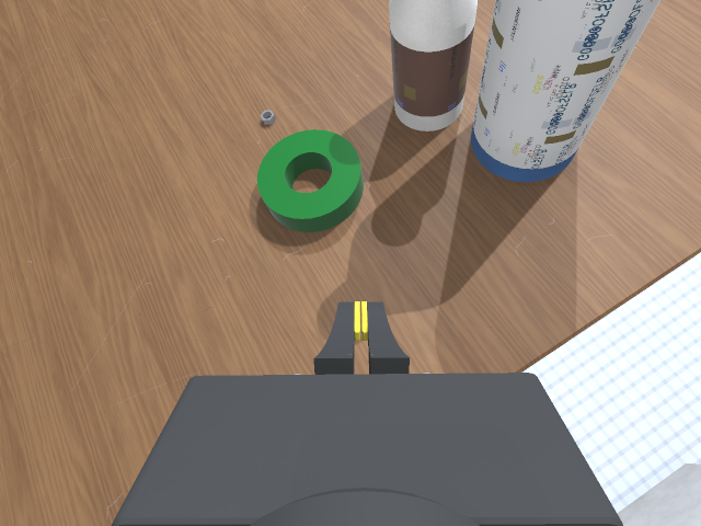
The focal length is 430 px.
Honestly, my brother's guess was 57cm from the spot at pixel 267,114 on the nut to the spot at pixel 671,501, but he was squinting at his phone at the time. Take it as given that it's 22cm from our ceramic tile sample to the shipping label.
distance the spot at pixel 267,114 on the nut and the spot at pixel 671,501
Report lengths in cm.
About 102.2 centimeters
